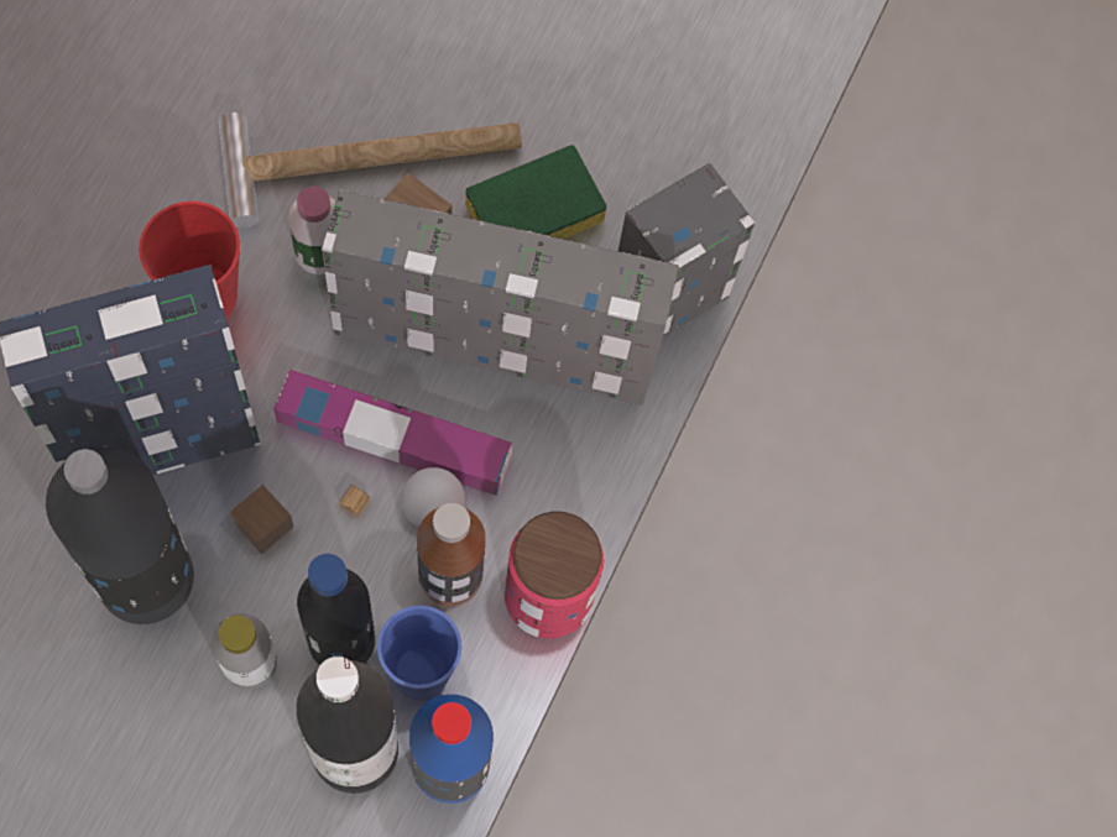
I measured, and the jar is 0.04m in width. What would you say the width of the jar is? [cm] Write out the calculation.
True size ≈ 4.0 cm (your figure)
There's nothing to calculate: the width is 4.0 cm.
